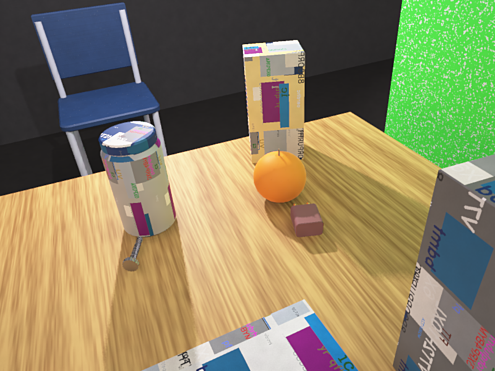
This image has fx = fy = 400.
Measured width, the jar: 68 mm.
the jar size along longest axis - 149 mm
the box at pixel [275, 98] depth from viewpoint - 601 mm
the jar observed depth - 469 mm
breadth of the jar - 68 mm
